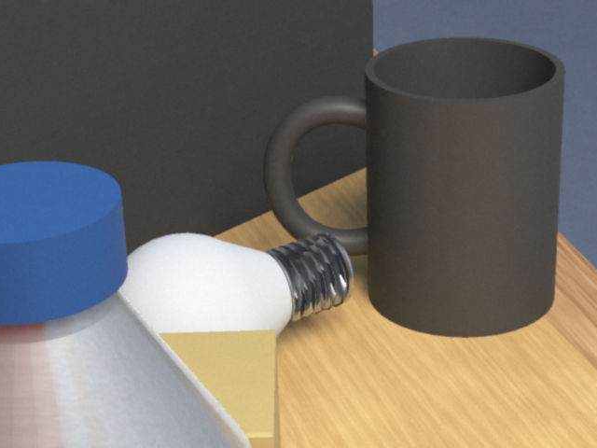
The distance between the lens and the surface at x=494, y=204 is 0.49 meters.
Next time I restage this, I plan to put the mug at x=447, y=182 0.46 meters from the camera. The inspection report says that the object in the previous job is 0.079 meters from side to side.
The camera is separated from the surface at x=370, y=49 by 0.63 meters.
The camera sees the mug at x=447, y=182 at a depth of 0.48 meters.
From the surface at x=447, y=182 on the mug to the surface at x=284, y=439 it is 0.1 meters.
